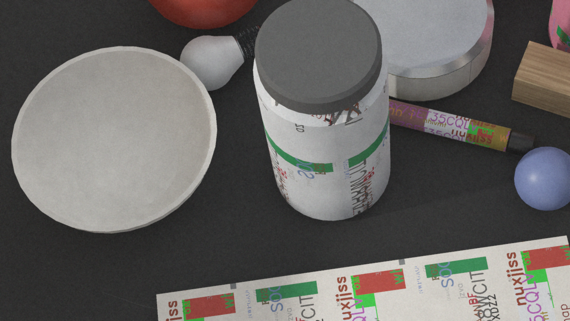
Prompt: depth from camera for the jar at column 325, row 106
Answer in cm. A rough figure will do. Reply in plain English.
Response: It's roughly 58 centimeters from the lens.

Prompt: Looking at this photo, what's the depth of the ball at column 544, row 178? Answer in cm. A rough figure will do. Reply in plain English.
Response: Close to 66 centimeters.

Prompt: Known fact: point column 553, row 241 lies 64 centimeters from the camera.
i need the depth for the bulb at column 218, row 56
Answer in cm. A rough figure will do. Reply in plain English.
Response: The depth is 69 centimeters.

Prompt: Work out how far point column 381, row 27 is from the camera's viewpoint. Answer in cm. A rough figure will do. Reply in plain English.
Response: The camera is 68 centimeters from point column 381, row 27.

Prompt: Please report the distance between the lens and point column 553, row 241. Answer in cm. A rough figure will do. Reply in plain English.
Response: 64 centimeters, going by the figure you gave.

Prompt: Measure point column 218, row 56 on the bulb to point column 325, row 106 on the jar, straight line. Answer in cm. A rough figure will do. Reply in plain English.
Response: I get 15 centimeters.

